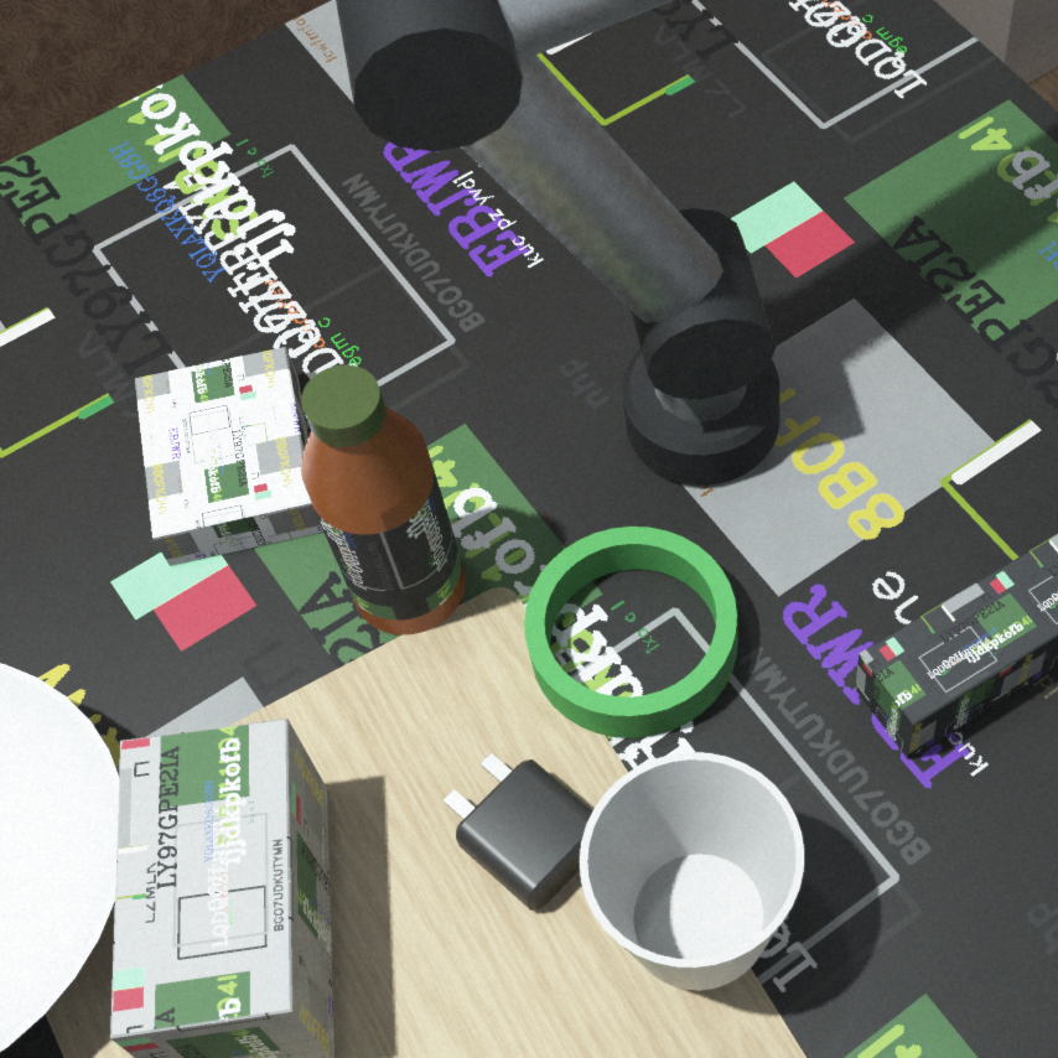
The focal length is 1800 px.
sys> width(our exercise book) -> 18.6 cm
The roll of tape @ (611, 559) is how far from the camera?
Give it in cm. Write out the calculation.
Real size ~ 9.2 cm
Endpoints: (531, 657), (735, 606)
Size in pixels = sqrt((735 - 531)**2 + (657 - 606)**2) = 210 px
Depth = focal length * real size / size in pixels = 1800 * 9.2 / 210 = 78.9 cm
